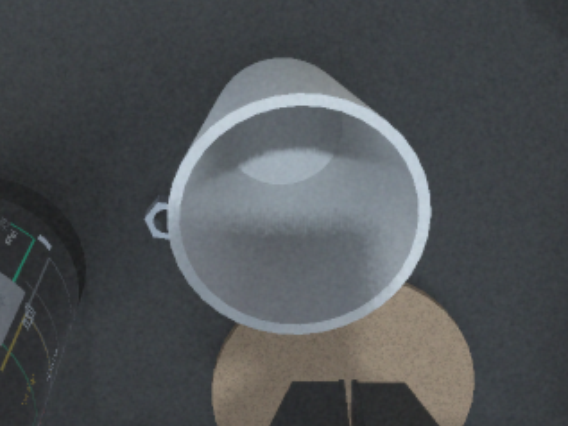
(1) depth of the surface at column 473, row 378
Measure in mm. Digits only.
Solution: 316
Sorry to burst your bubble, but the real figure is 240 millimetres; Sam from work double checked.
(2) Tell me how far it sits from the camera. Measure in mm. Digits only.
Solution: 240
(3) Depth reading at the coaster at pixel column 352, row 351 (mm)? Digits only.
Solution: 234
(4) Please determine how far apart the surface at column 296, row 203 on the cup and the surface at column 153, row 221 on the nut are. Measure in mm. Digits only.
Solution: 37
